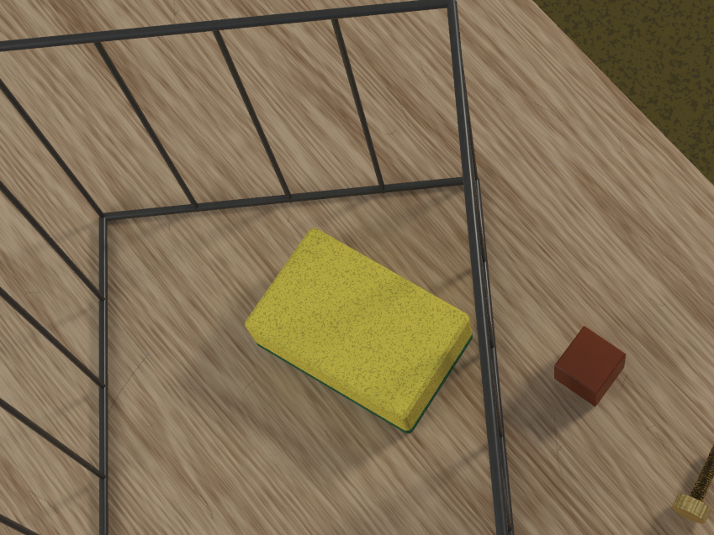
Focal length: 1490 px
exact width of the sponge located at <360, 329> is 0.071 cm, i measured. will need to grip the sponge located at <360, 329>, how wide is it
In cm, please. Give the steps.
0.071 cm can't be right, so I'll go by the picture.
Depth ≈ 80.4 cm
Edge pixels: (325, 385), (393, 272)
Span in pixels = √((393 - 325)² + (385 - 272)²) = 132 px
Physical span = depth · span in pixels / focal length = 80.4 · 132 / 1490 = 7.1 cm
